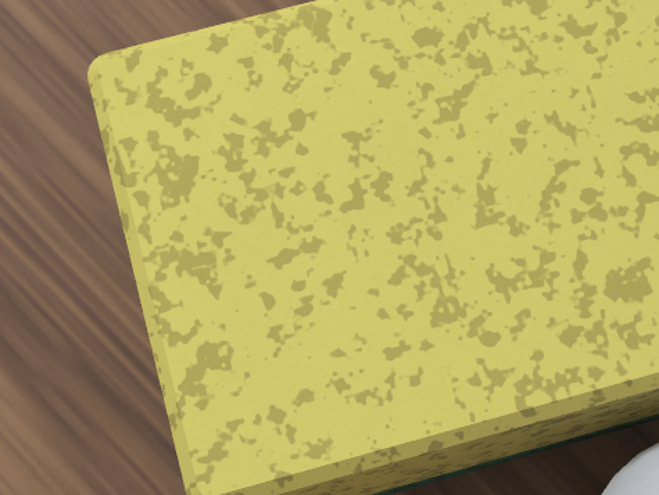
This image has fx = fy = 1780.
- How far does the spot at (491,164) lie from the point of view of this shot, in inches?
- The camera is 10.7 inches from the spot at (491,164).
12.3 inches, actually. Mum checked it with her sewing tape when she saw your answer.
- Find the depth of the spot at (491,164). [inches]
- The camera is 12.3 inches from the spot at (491,164).
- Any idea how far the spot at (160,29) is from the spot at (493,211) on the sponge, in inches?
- 3.8 inches
